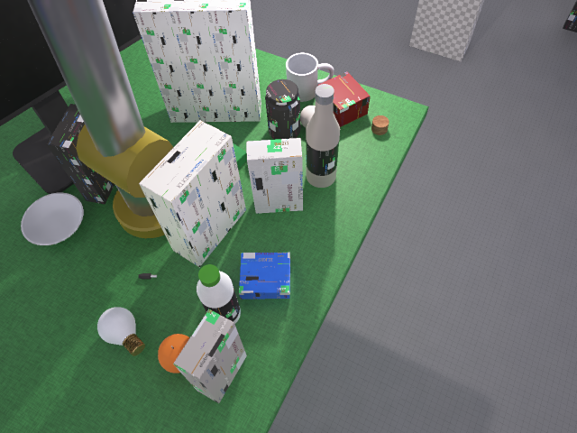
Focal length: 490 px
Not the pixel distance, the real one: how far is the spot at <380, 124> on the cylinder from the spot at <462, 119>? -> 1395 mm.
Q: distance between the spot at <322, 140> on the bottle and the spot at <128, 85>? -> 328 mm.
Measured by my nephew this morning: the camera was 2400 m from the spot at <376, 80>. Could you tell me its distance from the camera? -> That 2400 m doesn't fit this picture. I'd estimate 2394 mm.
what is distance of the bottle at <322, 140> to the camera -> 851 mm.
